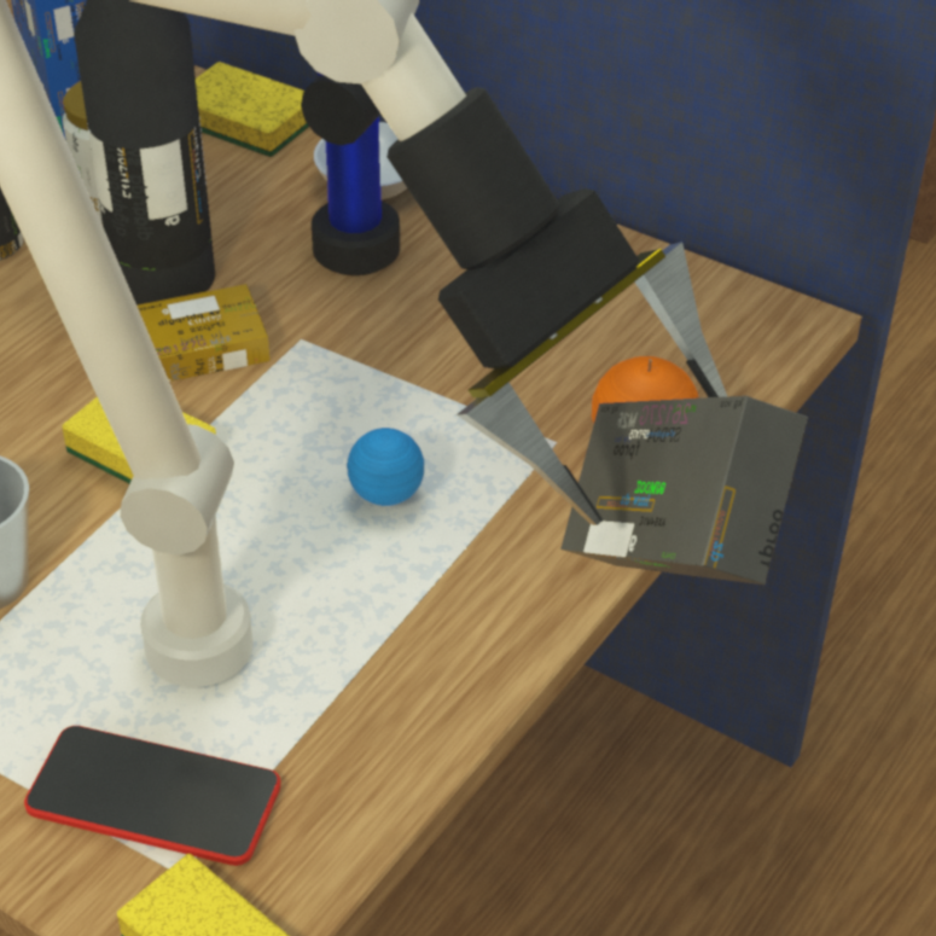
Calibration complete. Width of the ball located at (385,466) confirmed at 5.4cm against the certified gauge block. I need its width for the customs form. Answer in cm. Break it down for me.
Physical size = 5.4 cm (given)
So the width is 5.4 cm.
